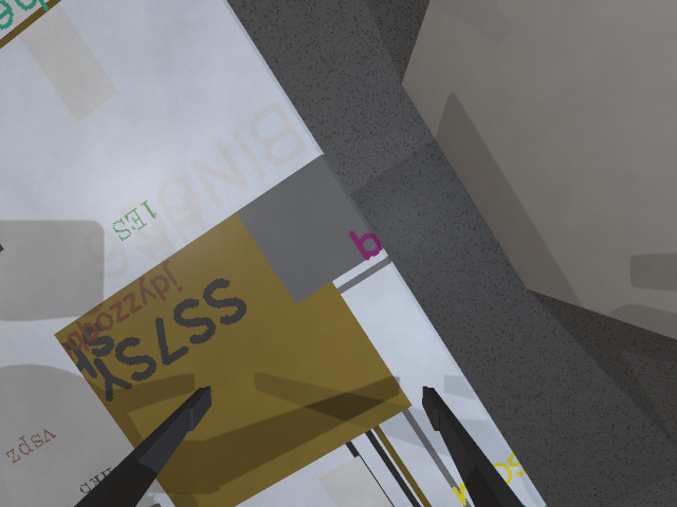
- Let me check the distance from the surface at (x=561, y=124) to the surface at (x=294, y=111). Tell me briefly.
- The distance is about 50.2 centimetres.
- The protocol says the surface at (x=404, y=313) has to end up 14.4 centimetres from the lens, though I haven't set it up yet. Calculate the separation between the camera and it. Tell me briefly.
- Maybe 14.8 centimetres.
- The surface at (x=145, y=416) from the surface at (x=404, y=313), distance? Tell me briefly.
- Roughly 15.3 centimetres in a straight line.
